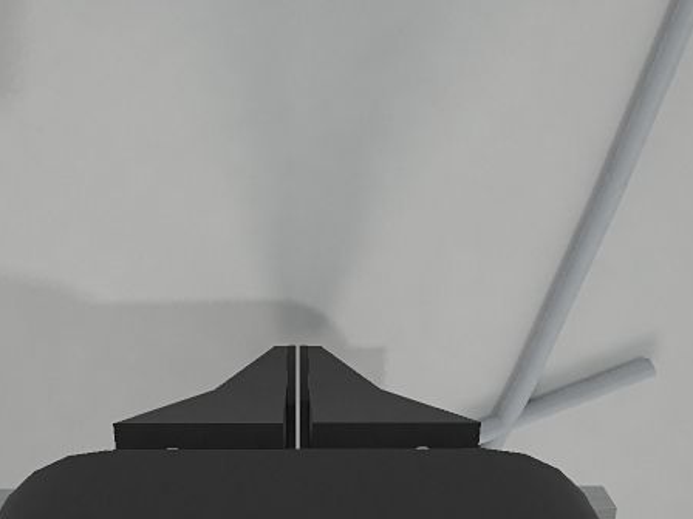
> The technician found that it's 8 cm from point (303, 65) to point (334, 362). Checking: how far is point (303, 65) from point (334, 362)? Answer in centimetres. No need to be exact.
8
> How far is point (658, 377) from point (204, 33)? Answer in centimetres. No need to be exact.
18
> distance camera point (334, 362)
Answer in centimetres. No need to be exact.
19
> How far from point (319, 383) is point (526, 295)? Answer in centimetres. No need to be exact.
8
